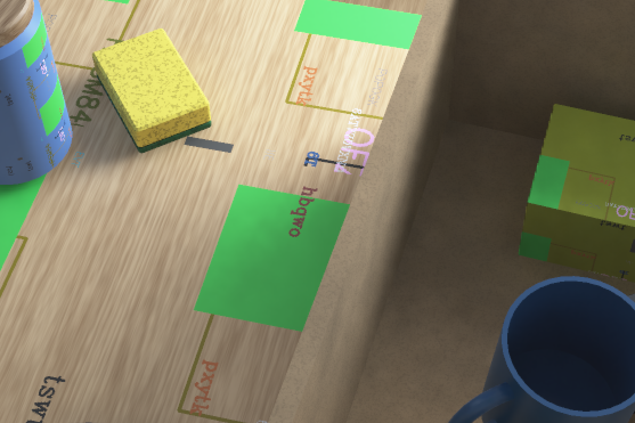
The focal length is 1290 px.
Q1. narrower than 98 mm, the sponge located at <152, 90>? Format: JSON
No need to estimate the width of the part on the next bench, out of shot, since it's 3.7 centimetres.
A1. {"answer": true}

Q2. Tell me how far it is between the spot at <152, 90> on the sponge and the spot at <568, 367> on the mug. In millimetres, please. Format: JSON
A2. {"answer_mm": 401}

